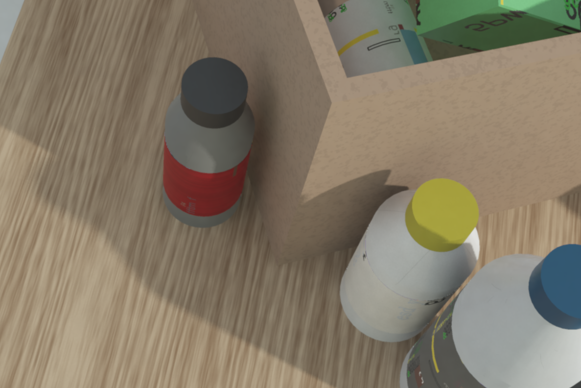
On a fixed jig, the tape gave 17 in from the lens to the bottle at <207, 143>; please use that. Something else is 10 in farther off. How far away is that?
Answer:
27 in
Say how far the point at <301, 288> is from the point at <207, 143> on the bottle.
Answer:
4.3 in
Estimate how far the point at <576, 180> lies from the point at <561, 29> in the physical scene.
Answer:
4.3 in
